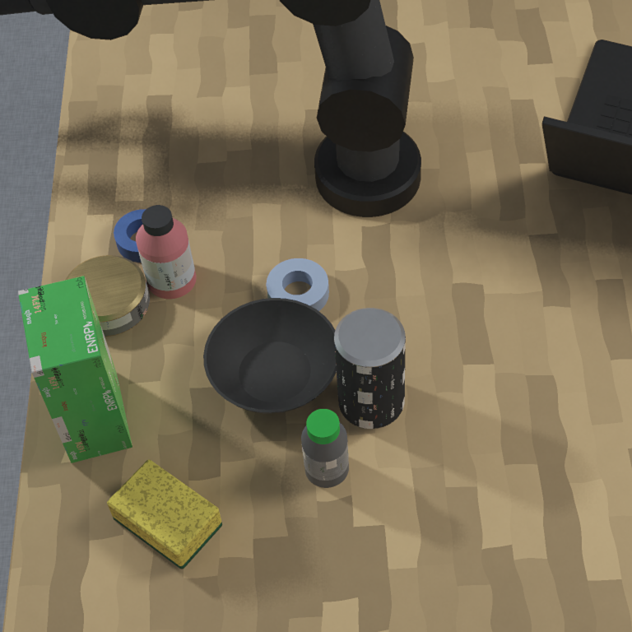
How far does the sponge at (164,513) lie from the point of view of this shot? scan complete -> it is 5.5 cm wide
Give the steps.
True size ≈ 5.5 cm (given)
Edge pixels: (144, 541), (185, 484)
Size in pixels = sqrt((185 - 144)^2 + (541 - 484)^2) = 70 px
Focal length ≈ 1270 px
Depth = focal length * true size / size in pixels = 1270 * 5.5 / 70 = 99.8 cm
